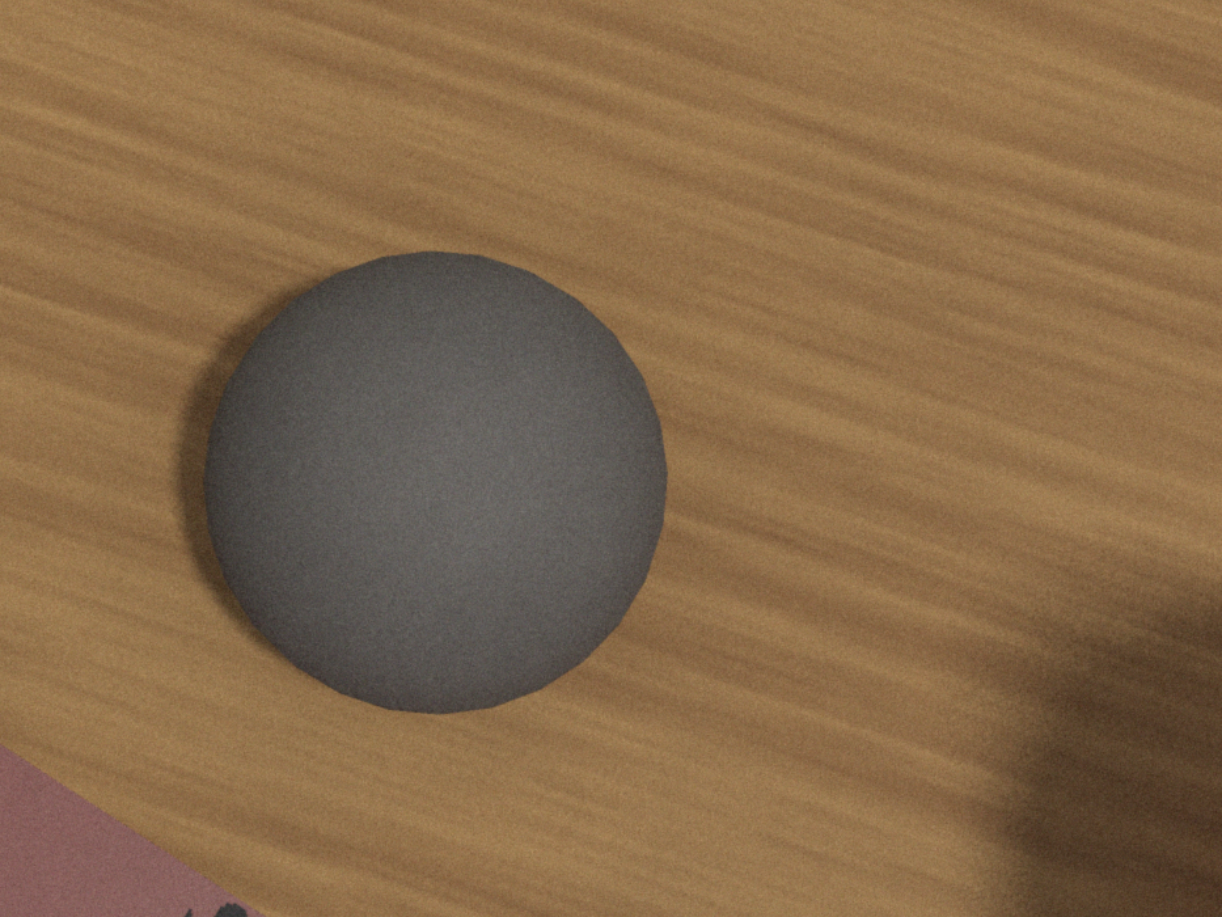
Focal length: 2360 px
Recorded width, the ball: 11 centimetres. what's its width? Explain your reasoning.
Actual size ≈ 11.0 cm (given)
So the width is 11.0 cm.
